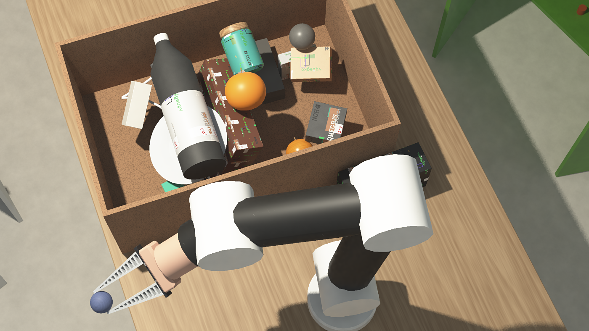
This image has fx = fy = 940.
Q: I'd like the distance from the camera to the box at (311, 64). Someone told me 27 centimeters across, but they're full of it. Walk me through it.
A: Actual size ≈ 8.8 cm
Opposite edges: (290, 64), (331, 63)
Apparent size = √((331 - 290)² + (64 - 63)²) = 41 px
Distance = focal length × actual size / apparent size = 940 × 8.8 / 41 = 201.8 cm
